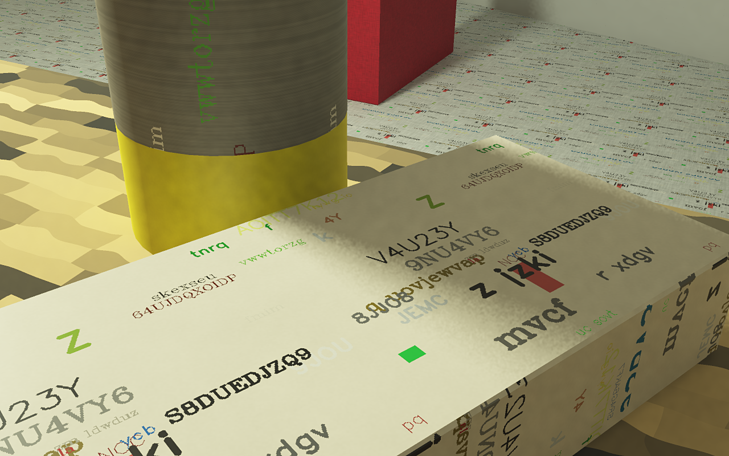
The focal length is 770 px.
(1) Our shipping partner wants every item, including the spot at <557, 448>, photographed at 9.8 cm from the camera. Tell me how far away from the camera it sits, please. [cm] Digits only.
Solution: 17
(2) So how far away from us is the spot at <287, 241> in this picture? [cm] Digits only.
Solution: 19.1
